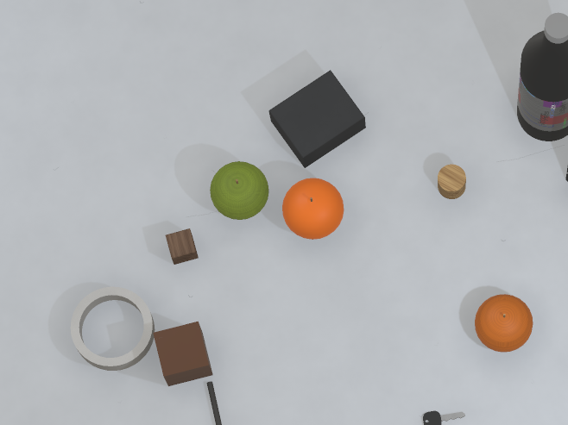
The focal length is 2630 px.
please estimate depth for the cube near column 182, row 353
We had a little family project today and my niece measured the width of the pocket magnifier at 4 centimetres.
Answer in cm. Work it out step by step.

True span ≈ 5.4 cm
Opposite edges: (160, 359), (205, 348)
Apparent span = √((205 − 160)² + (359 − 348)²) = 46 px
Depth = focal length × true span / apparent span = 2630 × 5.4 / 46 = 308.7 cm
